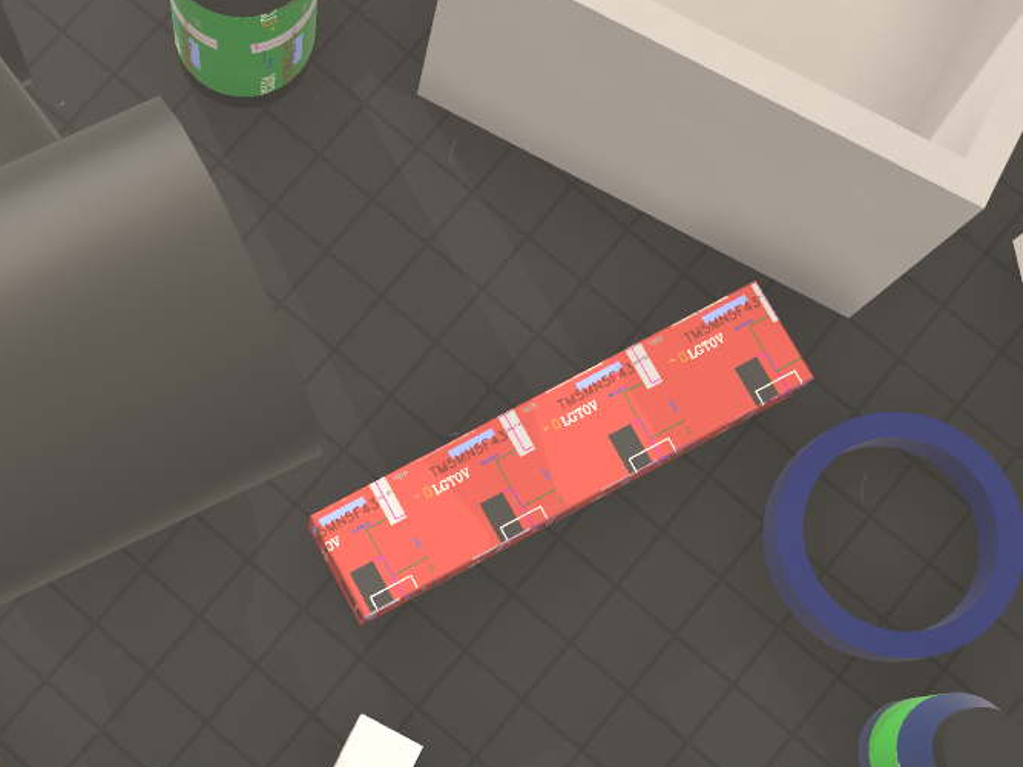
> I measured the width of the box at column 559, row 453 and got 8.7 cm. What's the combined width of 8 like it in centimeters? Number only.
69.6
